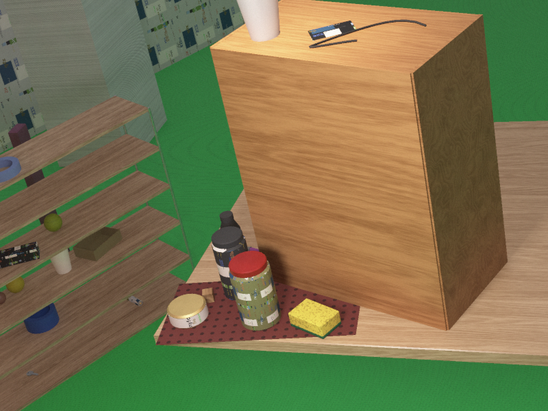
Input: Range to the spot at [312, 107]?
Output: 201 cm
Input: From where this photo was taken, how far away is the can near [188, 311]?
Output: 227 cm
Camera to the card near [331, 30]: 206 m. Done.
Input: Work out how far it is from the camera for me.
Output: Roughly 206 cm. The 206 m figure must have the wrong number or unit.
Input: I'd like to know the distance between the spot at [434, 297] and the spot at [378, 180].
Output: 26 cm
